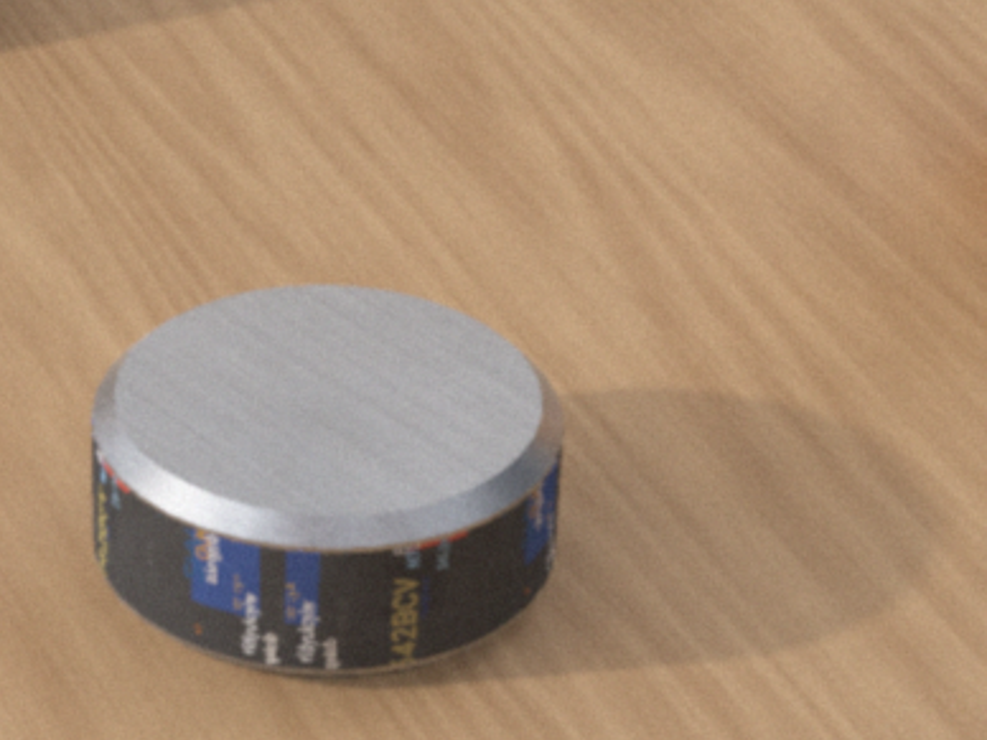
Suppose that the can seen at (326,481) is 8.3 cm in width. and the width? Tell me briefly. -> 8.3 cm
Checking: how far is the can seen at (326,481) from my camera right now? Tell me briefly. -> 72.3 cm from the camera.
